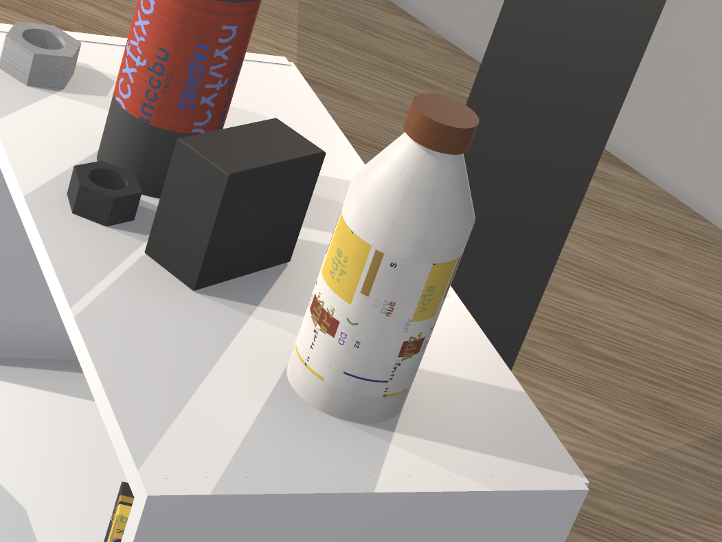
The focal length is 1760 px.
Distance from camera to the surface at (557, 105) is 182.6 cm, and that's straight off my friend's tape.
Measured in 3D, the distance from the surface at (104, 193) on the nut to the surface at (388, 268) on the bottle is 15.5 cm.
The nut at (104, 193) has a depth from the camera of 73.9 cm.
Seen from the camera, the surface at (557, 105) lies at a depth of 182.6 cm.
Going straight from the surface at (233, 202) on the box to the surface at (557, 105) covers 115.6 cm.
